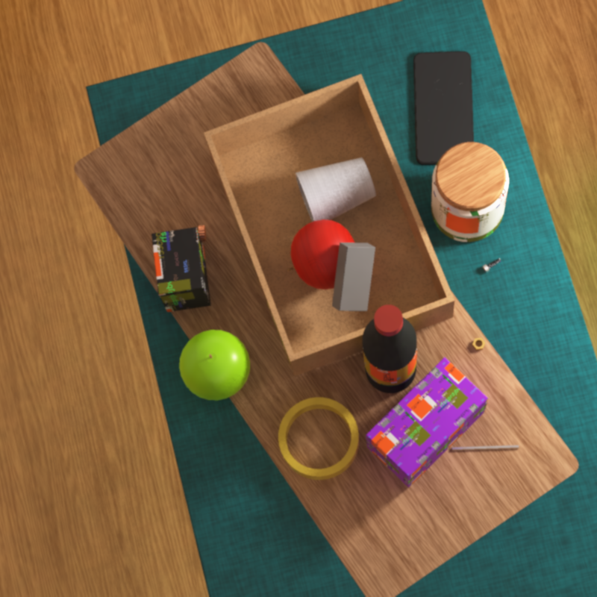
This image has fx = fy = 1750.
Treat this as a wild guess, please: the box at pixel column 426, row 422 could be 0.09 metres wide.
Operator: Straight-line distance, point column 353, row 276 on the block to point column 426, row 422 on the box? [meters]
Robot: 0.19 metres.
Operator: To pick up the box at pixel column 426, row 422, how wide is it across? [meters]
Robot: 0.08 metres.
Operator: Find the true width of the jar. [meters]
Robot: 0.08 metres.
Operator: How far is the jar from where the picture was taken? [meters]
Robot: 1.97 metres.
